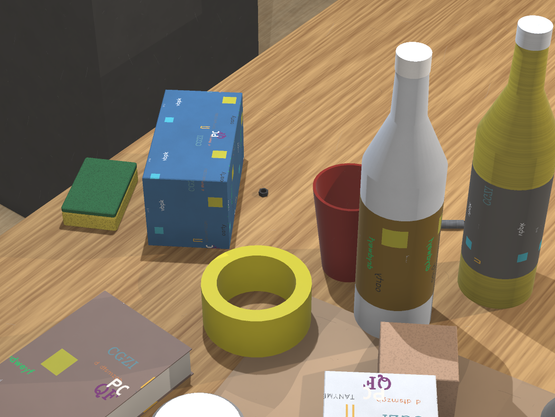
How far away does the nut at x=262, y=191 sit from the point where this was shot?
132.4 centimeters
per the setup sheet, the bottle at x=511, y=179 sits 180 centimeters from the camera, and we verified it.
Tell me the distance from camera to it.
180 centimeters
